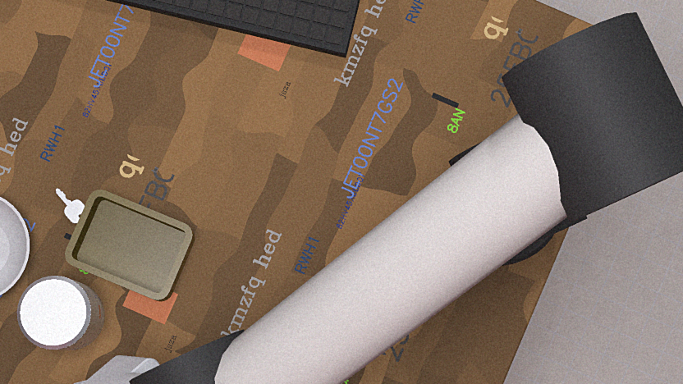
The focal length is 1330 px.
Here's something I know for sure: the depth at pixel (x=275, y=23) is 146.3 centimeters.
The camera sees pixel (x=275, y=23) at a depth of 146.3 centimeters.
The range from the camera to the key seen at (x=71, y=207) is 143.9 centimeters.
